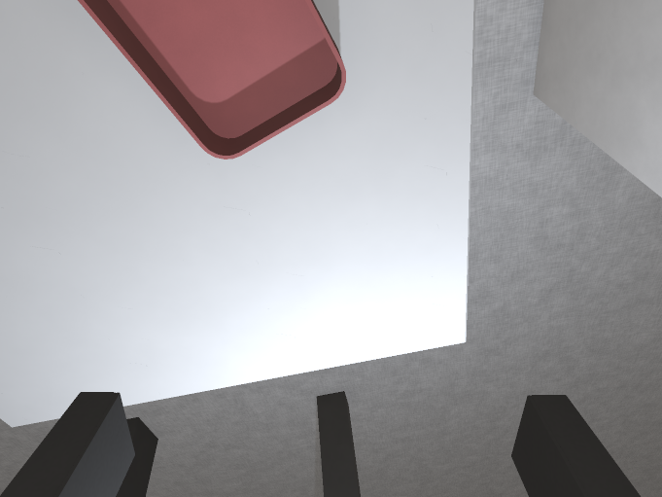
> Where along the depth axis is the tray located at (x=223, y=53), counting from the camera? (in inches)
10.9 inches
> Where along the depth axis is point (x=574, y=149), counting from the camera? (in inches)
41.4 inches
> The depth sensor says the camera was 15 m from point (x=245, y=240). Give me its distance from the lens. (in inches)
About 14.8 inches, going by the photo. Is 15 m a typo?
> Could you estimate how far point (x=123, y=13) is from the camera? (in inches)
10.1 inches
